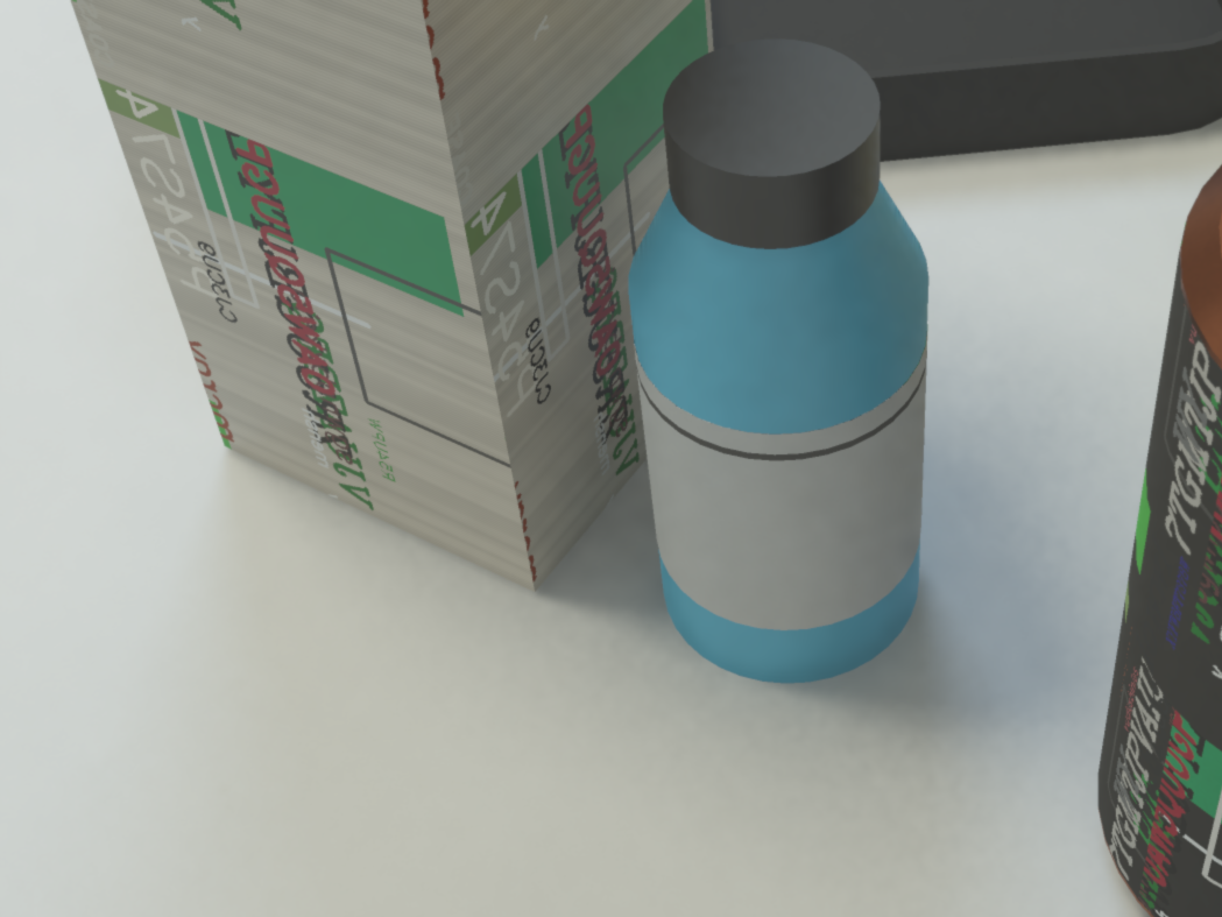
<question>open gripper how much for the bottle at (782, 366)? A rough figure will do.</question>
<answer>Roughly 0.04 metres.</answer>
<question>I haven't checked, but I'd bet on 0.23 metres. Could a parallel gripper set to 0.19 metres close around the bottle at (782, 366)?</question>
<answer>yes</answer>
